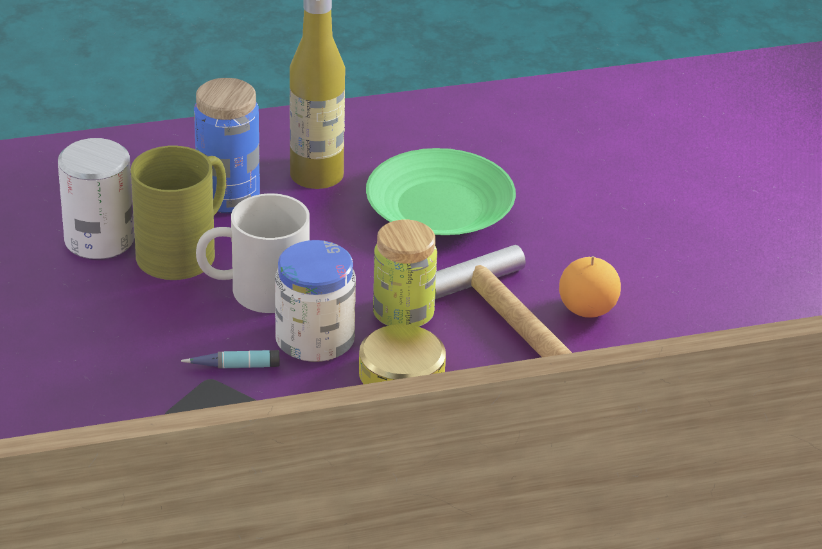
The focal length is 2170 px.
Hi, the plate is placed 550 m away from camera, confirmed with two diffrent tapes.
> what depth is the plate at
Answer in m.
I think there's been a mix-up: it looks like 2.4 m, not 550 m.
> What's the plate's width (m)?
0.16 m or so.
